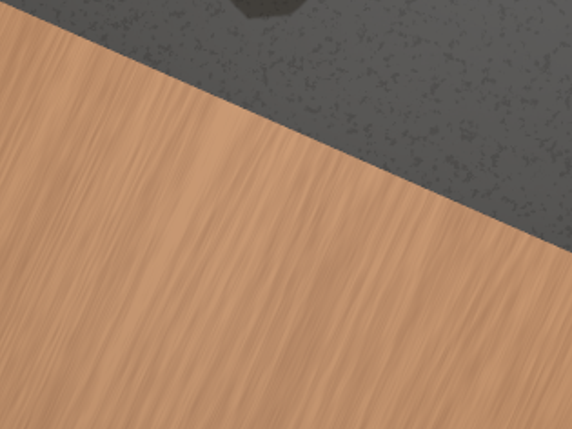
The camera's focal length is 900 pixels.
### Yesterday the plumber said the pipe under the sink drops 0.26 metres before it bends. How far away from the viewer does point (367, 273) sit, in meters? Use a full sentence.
Along the camera's viewing axis, point (367, 273) is 0.202 metres out.

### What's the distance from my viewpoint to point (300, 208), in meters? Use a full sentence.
The range from the camera to point (300, 208) is 0.203 metres.

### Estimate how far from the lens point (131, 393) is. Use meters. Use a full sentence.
In camera coordinates, point (131, 393) has a depth of 0.201 metres.

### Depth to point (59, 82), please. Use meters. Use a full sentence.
Seen from the camera, point (59, 82) lies at a depth of 0.206 metres.

